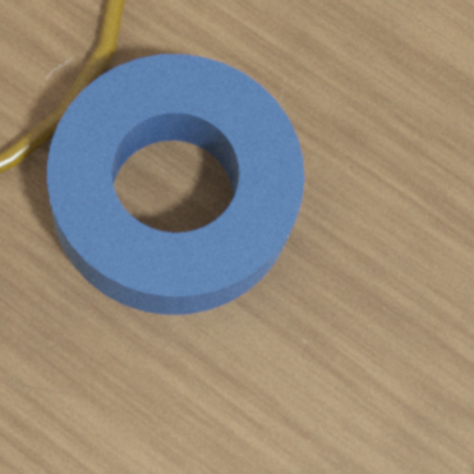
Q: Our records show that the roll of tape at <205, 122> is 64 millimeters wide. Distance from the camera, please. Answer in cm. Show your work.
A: True span ≈ 6.4 cm, as given
Endpoints: (47, 184), (303, 184)
Apparent span = 303 − 47 = 256 px
Focal length ≈ 1270 px
Distance from the camera = focal length × true span ÷ apparent span = 1270 × 6.4 ÷ 256 = 31.8 cm
